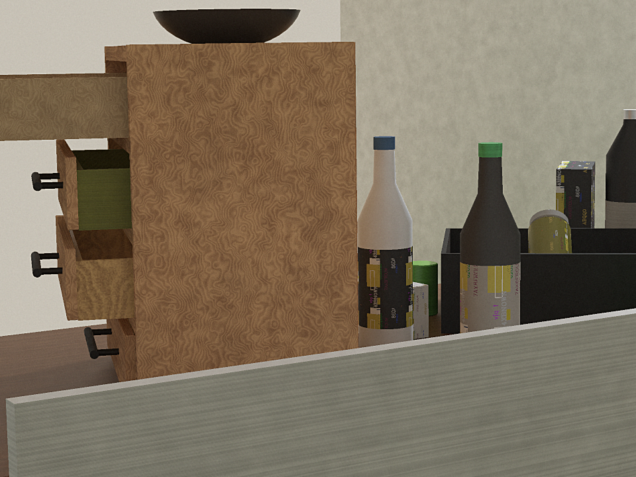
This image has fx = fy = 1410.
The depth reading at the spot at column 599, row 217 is 641 cm.
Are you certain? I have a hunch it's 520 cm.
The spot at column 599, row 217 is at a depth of 641 cm.
